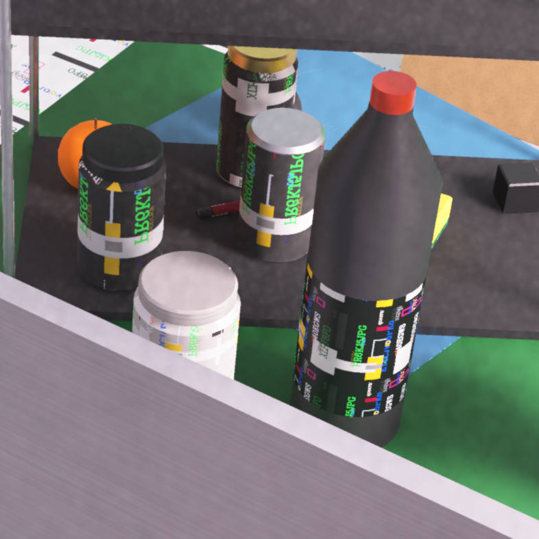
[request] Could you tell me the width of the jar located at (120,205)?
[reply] Measured across, the jar located at (120,205) comes to 0.07 metres.
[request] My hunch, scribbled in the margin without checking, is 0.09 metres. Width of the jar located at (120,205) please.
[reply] In reality, the jar located at (120,205) is 0.07 metres wide.
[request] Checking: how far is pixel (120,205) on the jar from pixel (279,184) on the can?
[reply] The straight-line distance between pixel (120,205) on the jar and pixel (279,184) on the can is 0.14 metres.
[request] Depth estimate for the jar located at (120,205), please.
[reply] Seen from the camera, the jar located at (120,205) lies at a depth of 1.38 metres.
